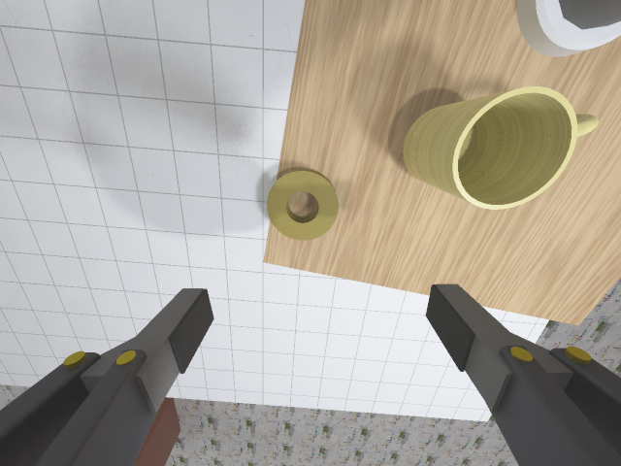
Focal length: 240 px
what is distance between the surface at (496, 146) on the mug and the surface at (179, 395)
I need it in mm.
approx. 521 mm
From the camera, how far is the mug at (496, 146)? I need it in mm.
approx. 193 mm
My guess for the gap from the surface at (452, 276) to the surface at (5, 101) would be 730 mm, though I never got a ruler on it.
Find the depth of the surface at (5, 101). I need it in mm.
approx. 216 mm
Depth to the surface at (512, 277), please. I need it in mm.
approx. 274 mm
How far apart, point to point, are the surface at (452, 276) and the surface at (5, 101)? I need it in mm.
approx. 483 mm
